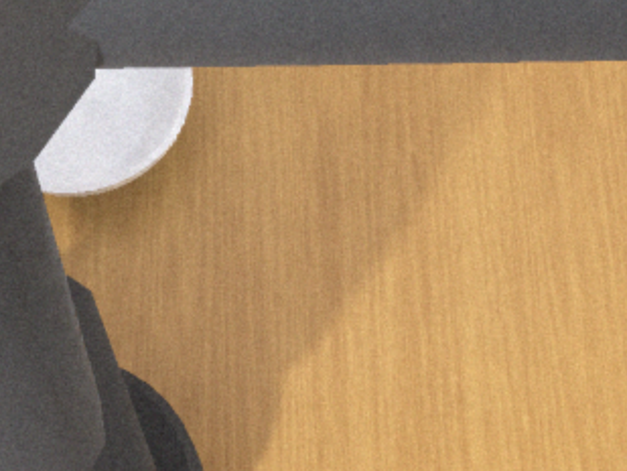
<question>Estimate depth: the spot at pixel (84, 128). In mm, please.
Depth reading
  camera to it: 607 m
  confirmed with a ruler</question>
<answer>I think there's been a mix-up: it looks like 607mm, not 607 m.</answer>
